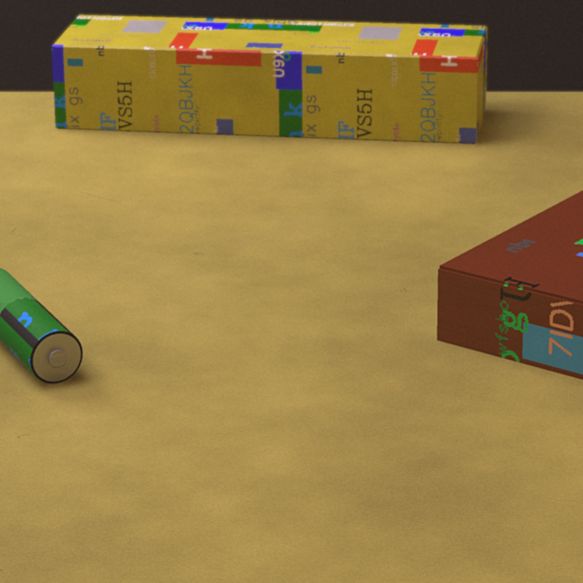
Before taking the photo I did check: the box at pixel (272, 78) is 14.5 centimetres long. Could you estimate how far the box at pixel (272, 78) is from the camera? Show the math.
Physical span ≈ 14.5 cm, as given
Edge pixels: (53, 73), (485, 85)
Span in the image = √((485 - 53)² + (85 - 73)²) = 432 px
Focal length ≈ 2510 px
Depth = focal length × physical span / span in the image = 2510 × 14.5 / 432 = 84.2 cm
